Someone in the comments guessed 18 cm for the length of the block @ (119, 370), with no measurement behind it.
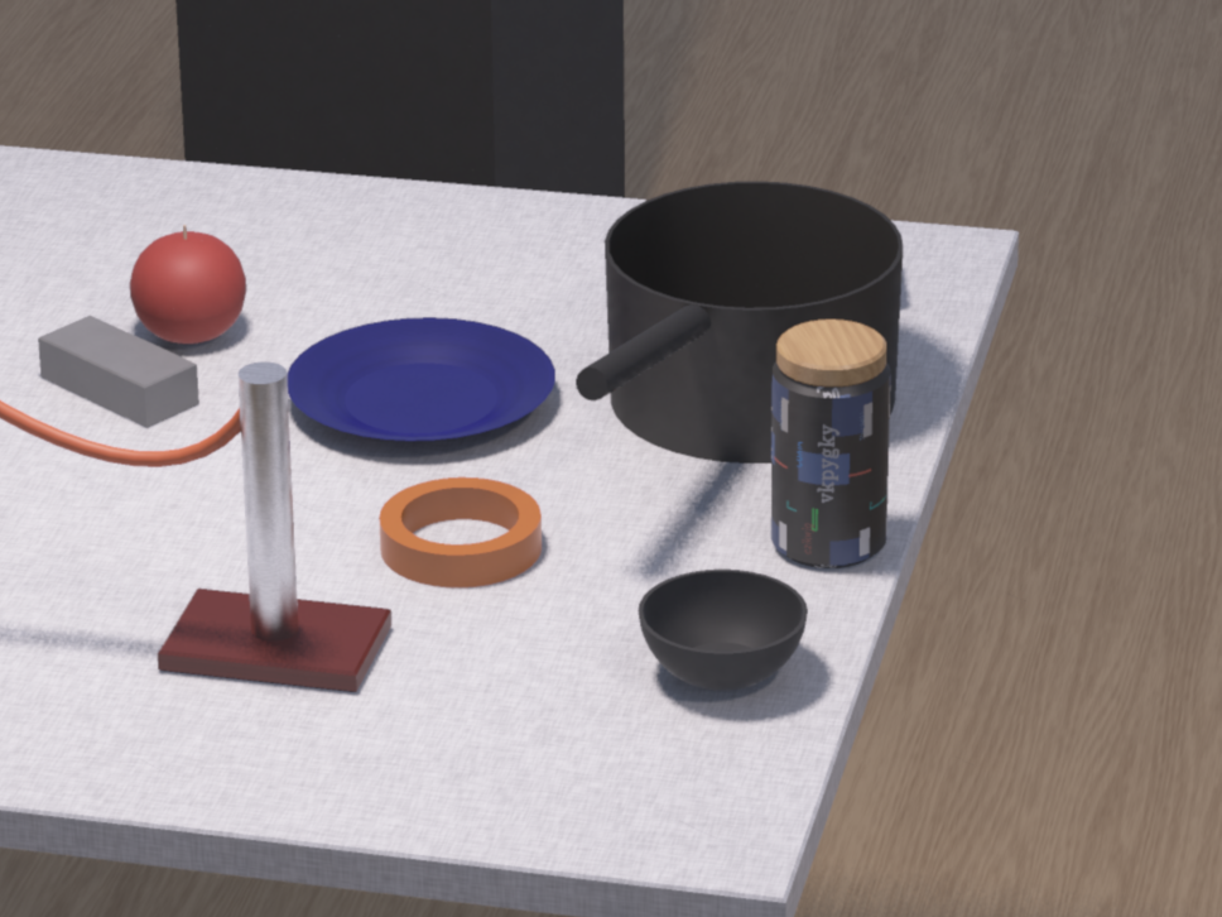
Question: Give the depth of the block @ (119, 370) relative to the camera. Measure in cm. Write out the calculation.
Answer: Physical size ≈ 12.1 cm
Endpoints: (43, 336), (194, 406)
Apparent size = √((194 - 43)² + (406 - 336)²) = 166 px
Focal length ≈ 4760 px
Distance from the camera = focal length × physical size / apparent size = 4760 × 12.1 / 166 = 347.0 cm
